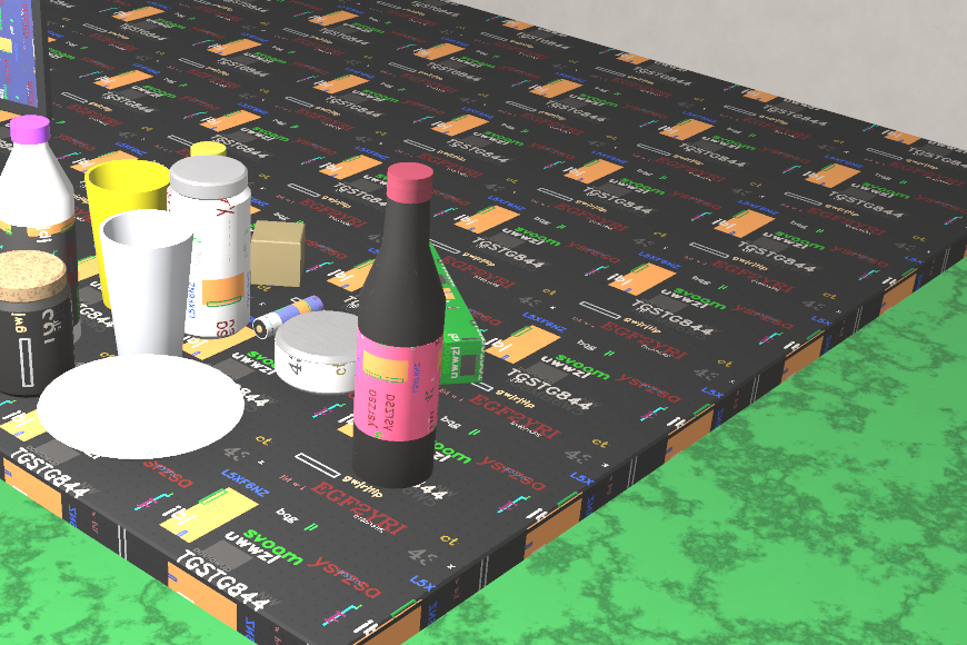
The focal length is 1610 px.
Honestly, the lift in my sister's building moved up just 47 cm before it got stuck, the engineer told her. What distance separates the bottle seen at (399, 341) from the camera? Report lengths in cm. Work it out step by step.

Actual span ≈ 5.8 cm
Edge pixels: (358, 322), (444, 328)
Span in pixels = √((444 - 358)² + (328 - 322)²) = 86 px
Distance = focal length · actual span / span in pixels = 1610 · 5.8 / 86 = 108.6 cm
